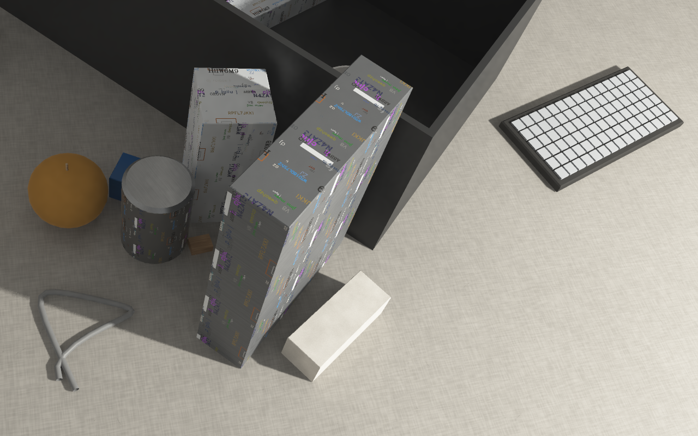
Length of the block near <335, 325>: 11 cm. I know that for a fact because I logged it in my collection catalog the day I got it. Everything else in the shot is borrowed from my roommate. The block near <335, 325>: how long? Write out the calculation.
Real size = 11.0 cm (your figure)
There's nothing to calculate: the length is 11.0 cm.
